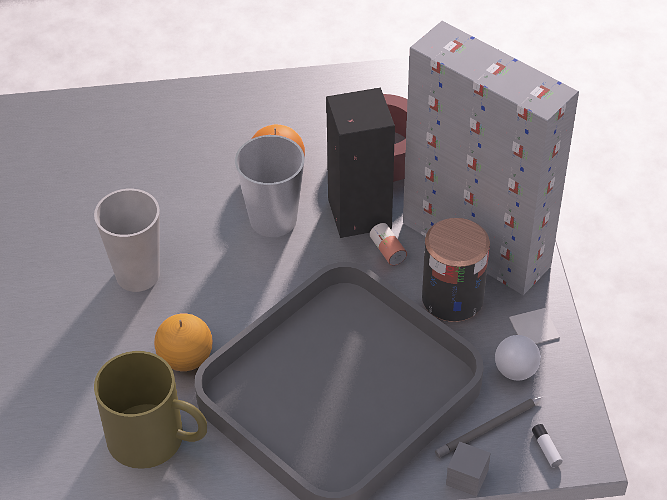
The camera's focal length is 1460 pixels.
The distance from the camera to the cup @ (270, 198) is 1.8 metres.
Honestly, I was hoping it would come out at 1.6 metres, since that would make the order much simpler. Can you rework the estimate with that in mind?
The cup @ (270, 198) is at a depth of 1.8 metres.
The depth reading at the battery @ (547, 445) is 1.6 metres.
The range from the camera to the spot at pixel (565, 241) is 2.9 metres.
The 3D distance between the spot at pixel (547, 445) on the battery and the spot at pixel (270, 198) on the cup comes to 0.4 metres.
